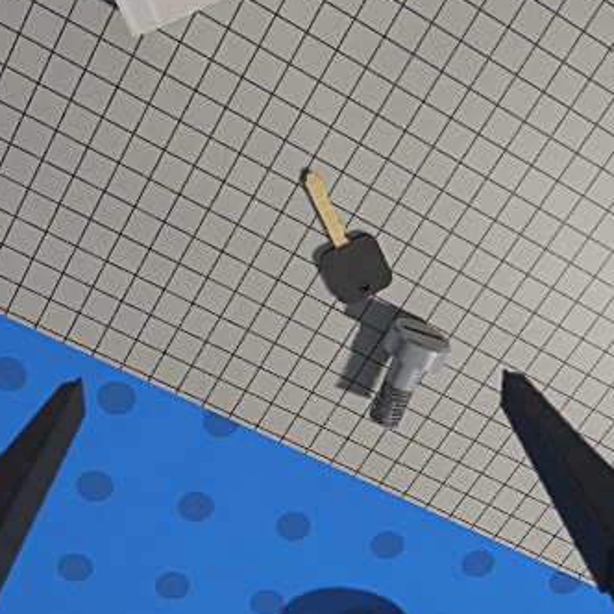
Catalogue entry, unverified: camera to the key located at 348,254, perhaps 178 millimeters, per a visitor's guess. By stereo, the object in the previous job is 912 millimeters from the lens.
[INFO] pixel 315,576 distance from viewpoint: 306 millimeters
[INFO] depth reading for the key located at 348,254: 244 millimeters
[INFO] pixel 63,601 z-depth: 302 millimeters
